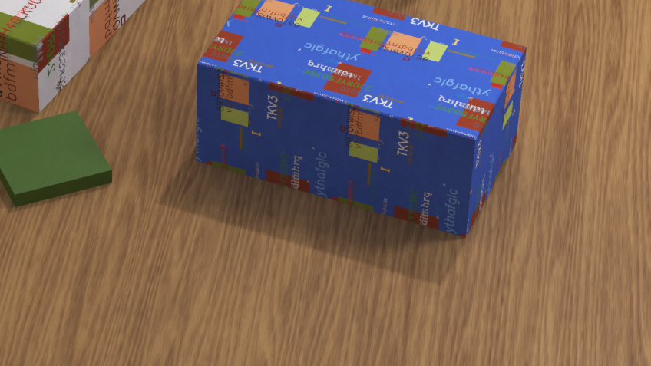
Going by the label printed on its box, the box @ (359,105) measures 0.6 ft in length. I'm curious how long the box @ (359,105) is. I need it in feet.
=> 0.6 ft
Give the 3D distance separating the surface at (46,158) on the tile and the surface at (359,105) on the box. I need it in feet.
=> 0.6 ft
